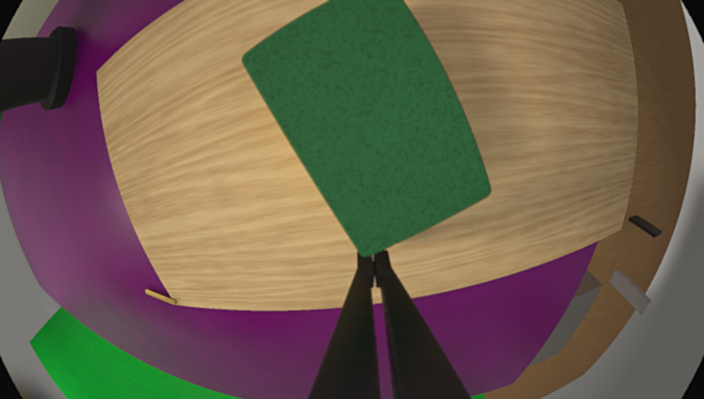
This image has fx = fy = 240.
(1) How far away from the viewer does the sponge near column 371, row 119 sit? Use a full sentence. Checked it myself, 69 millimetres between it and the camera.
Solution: The z-distance from the camera to the sponge near column 371, row 119 is 69 millimetres.
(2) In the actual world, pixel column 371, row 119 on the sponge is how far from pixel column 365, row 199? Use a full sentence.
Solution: Taking depth into account, pixel column 371, row 119 on the sponge and pixel column 365, row 199 are 26 millimetres apart.
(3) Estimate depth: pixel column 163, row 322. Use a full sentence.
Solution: Along the camera's viewing axis, pixel column 163, row 322 is 176 millimetres out.
